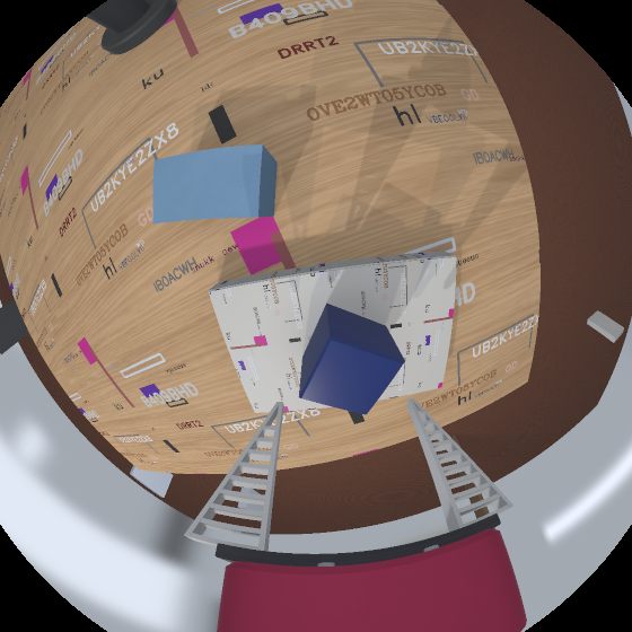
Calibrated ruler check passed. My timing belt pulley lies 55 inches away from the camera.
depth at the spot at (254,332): 6.7 inches
